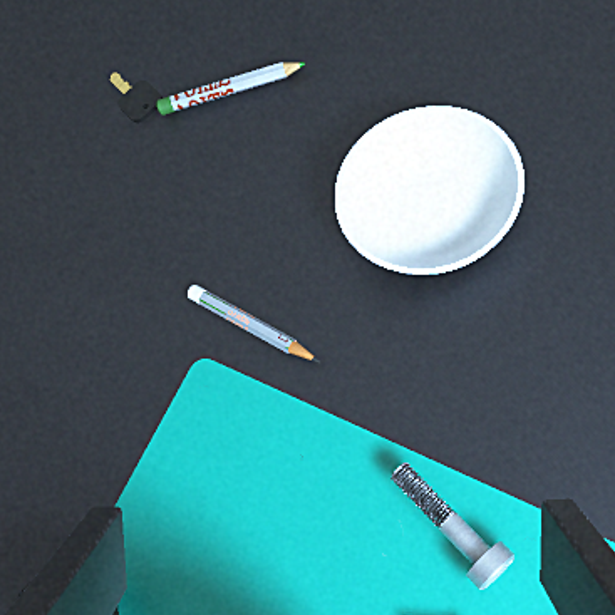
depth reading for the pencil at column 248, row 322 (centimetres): 45
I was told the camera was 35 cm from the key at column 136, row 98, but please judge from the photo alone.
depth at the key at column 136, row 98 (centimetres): 54
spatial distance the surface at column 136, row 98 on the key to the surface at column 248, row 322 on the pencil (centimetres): 19
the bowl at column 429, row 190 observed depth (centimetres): 46
